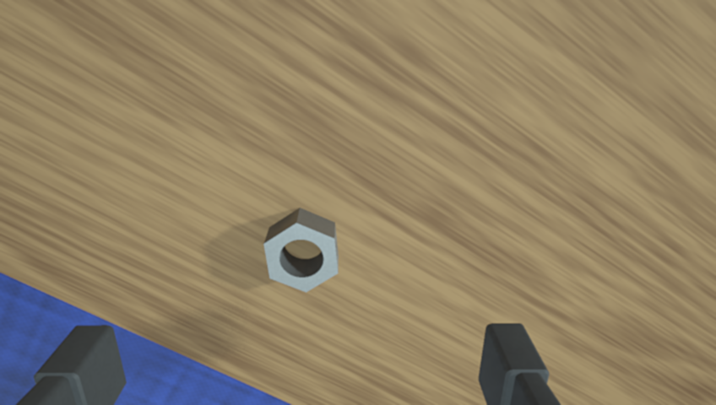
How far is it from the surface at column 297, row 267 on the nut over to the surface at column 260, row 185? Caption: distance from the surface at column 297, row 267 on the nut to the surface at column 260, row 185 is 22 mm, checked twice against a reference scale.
It comes to 22 mm.
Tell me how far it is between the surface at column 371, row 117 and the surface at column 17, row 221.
Straight line: 88 mm.
